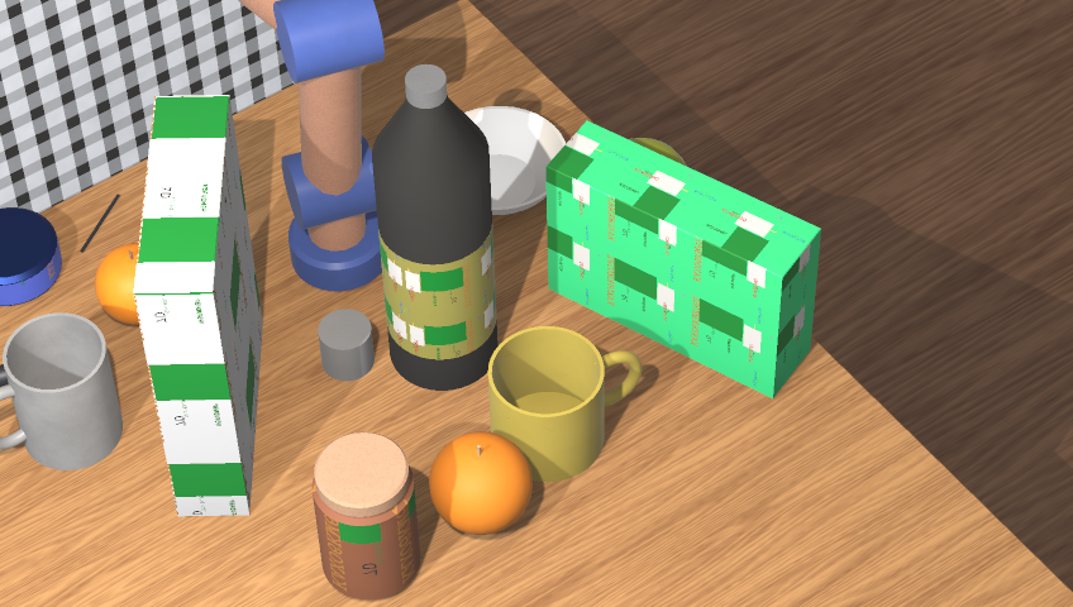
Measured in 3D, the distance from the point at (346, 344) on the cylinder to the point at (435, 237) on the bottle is 0.17 meters.
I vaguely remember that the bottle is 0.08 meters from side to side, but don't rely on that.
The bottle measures 0.09 meters across.
